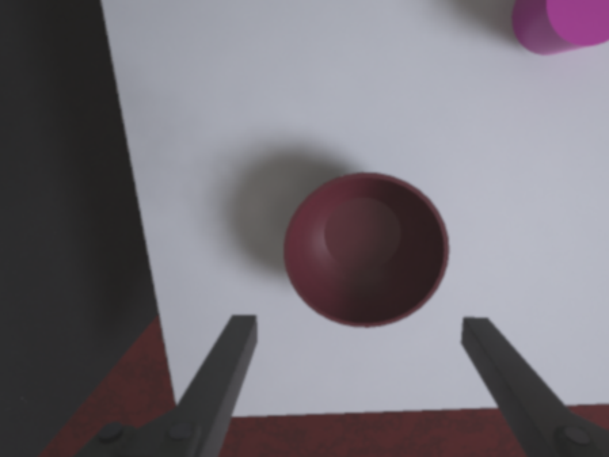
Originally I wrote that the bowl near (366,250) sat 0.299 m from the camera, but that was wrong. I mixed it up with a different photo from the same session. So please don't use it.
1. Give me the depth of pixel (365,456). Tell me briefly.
Somewhere near 1.107 m.
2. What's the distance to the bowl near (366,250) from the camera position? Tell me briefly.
Looks like 0.265 m.
